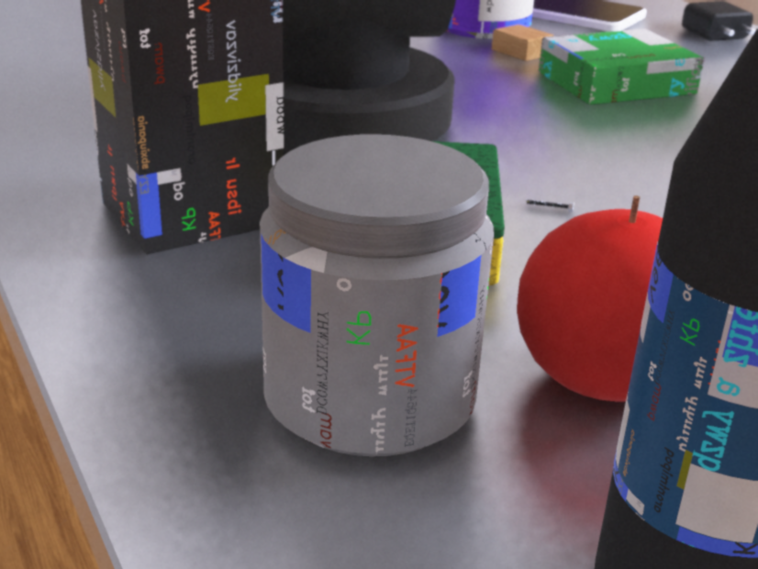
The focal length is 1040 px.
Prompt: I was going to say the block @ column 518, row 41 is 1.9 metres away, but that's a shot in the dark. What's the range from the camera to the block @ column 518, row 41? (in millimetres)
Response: 798 millimetres

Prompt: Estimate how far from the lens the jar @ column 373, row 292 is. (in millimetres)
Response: 341 millimetres

